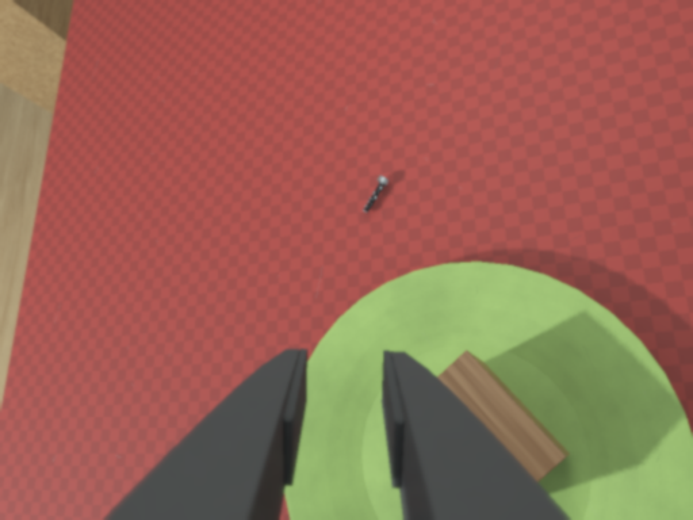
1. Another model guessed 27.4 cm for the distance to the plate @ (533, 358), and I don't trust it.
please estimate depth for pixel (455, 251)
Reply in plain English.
Somewhere near 42.5 cm.
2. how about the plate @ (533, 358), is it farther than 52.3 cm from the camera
no
